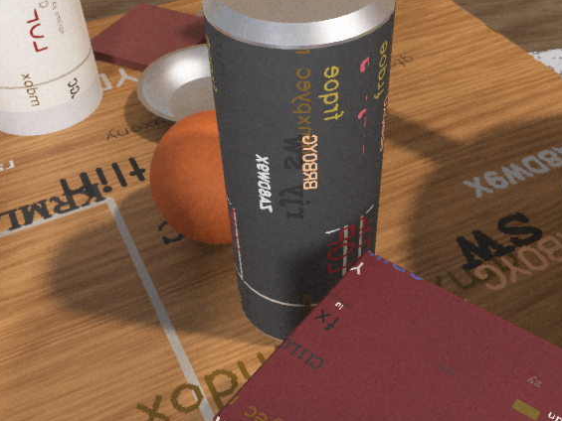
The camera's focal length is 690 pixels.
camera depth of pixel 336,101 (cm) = 18.3
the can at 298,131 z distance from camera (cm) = 18.8
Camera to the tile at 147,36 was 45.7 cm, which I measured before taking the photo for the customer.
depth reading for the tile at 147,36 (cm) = 45.7
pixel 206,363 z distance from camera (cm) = 27.7
